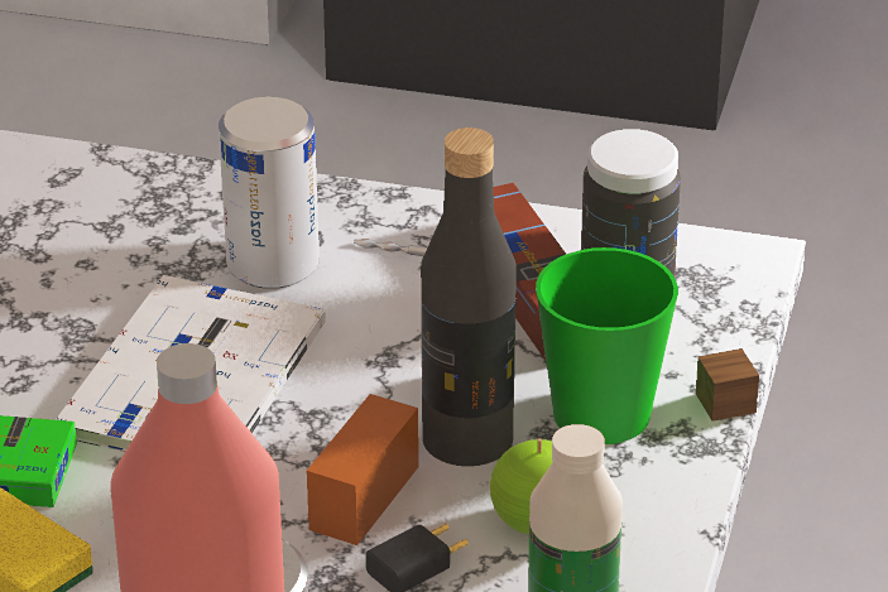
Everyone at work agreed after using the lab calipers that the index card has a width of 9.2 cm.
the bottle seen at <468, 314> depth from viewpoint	182 cm
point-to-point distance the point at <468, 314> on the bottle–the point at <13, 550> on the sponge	32 cm
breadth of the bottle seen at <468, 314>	6 cm
